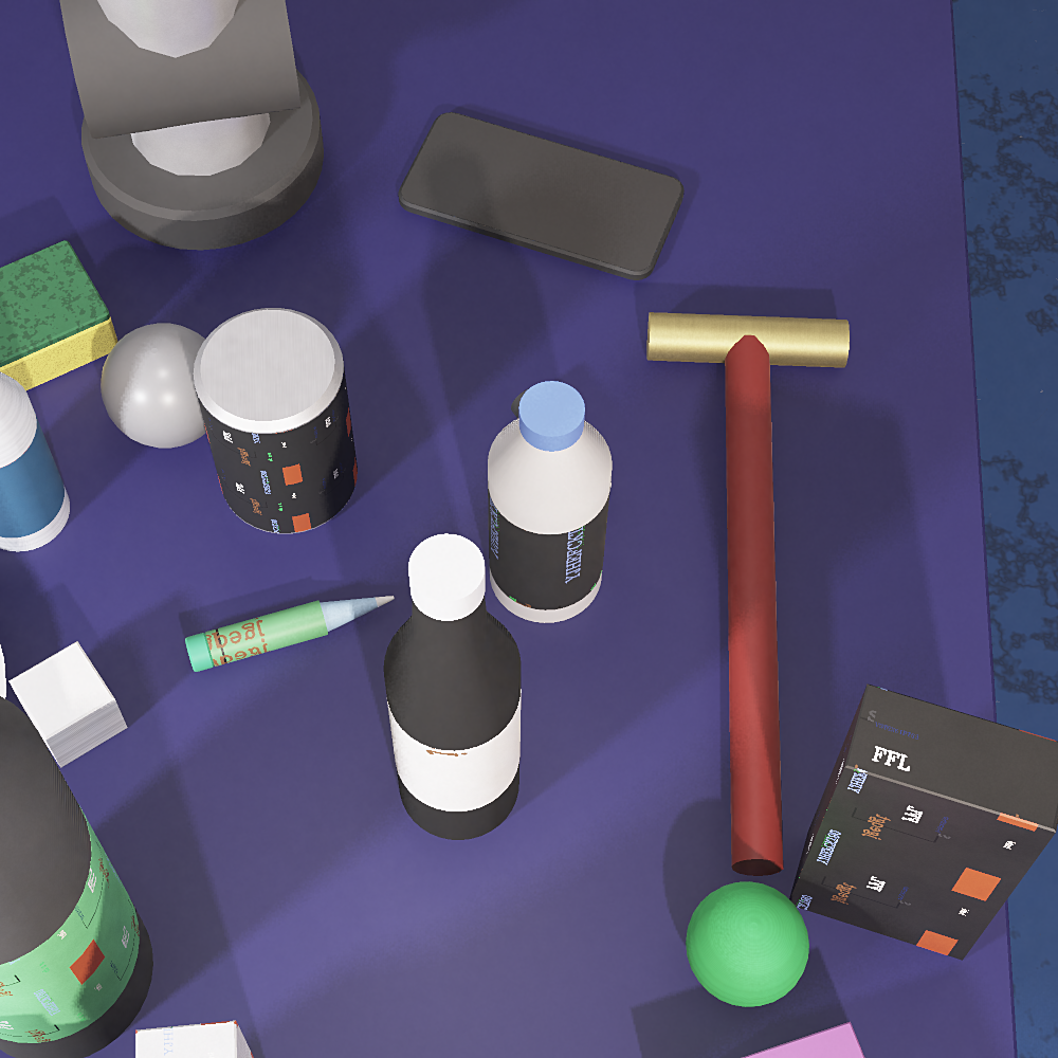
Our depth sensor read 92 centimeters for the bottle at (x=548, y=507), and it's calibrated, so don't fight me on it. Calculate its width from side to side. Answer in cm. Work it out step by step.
Distance from the camera = 92.0 cm (given)
Endpoints: (488, 502), (608, 502)
Size in pixels = 608 - 488 = 120 px
Focal length ≈ 1920 px
Actual size = distance from the camera * size in pixels / focal length = 92.0 * 120 / 1920 = 5.8 cm
